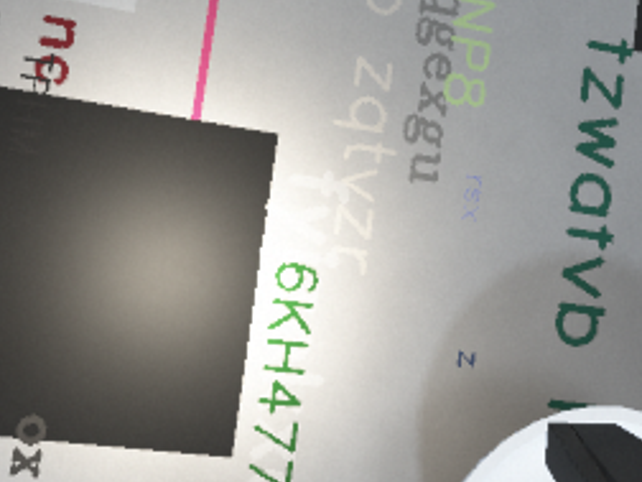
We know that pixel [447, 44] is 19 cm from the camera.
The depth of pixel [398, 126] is 19 cm.
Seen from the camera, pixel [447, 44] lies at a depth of 19 cm.
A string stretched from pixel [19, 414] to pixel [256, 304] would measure 5 cm.
